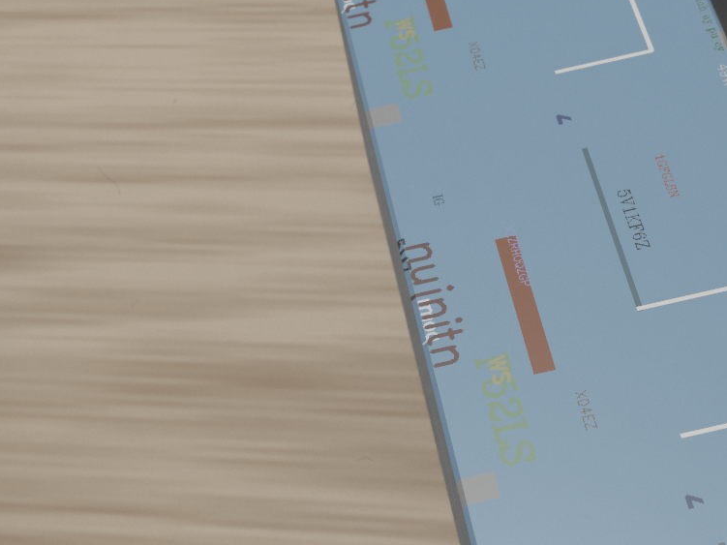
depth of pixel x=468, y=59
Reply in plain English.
The depth of pixel x=468, y=59 is 351 mm.
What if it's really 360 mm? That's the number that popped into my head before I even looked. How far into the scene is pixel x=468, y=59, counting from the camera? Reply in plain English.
Seen from the camera, pixel x=468, y=59 lies at a depth of 351 mm.
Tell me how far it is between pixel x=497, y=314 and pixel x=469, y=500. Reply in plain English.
Between pixel x=497, y=314 and pixel x=469, y=500, the distance is 36 mm.
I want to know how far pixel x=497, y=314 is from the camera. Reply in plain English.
The camera is separated from pixel x=497, y=314 by 312 mm.
